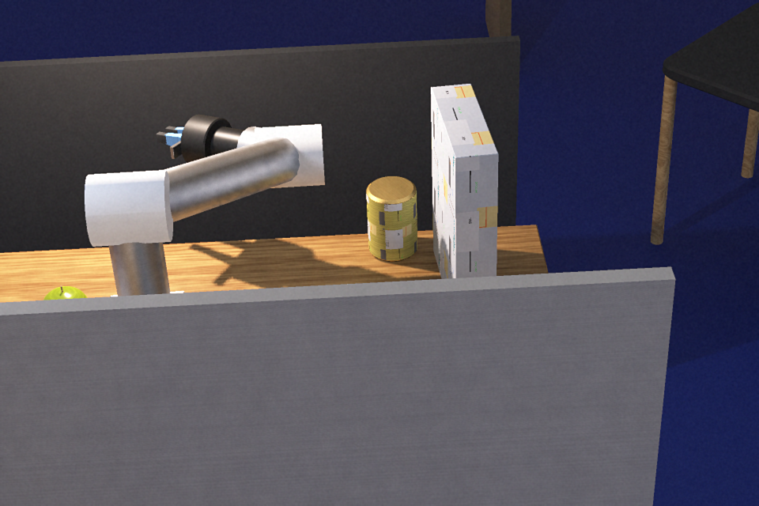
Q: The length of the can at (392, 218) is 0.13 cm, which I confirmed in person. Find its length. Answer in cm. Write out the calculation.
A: 0.13 cm can't be right, so I'll go by the picture.
Depth ~ 221.5 cm
Edges: (390, 176), (393, 261)
Apparent size = sqrt((393 - 390)**2 + (261 - 176)**2) = 85 px
Focal length ~ 1490 px
Real size = depth * apparent size / focal length = 221.5 * 85 / 1490 = 12.6 cm
